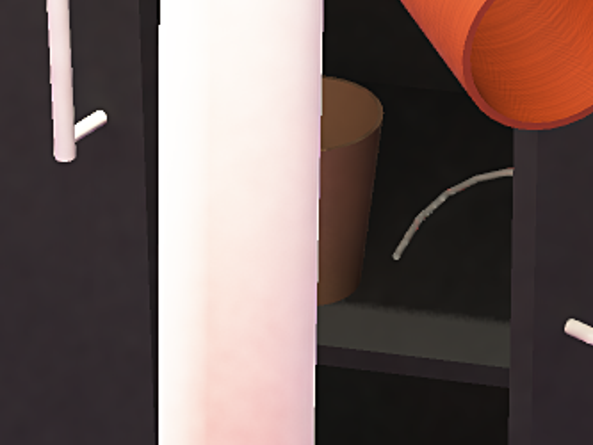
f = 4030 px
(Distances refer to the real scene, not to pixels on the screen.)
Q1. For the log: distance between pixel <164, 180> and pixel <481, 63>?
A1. 0.424 m.

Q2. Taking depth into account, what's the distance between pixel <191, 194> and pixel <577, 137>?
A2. 0.906 m.

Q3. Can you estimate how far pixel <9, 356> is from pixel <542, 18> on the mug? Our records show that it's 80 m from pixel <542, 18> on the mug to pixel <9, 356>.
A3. Roughly 0.874 m. The 80 m figure must have the wrong number or unit.

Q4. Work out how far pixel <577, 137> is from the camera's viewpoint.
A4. 1.909 m.

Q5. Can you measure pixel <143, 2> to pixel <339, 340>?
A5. 0.35 m.

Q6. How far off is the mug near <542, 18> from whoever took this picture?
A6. 1.454 m.

